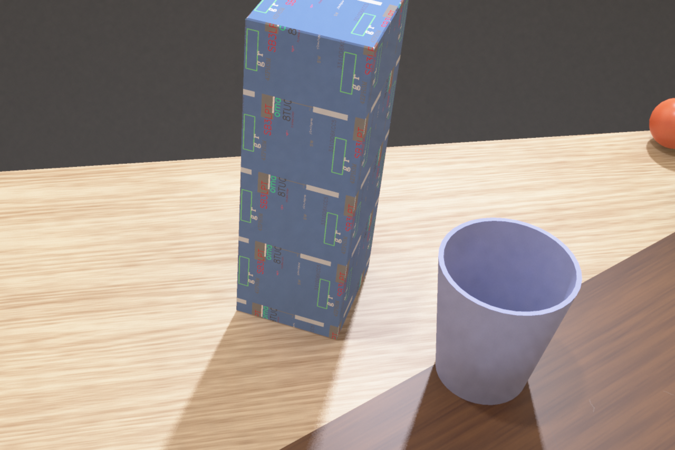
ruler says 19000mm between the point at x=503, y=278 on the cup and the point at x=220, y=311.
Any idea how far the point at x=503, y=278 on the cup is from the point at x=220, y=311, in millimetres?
I think there's been a mix-up: it looks like 184mm, not 19000mm.
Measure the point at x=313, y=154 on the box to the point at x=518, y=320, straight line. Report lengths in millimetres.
145mm
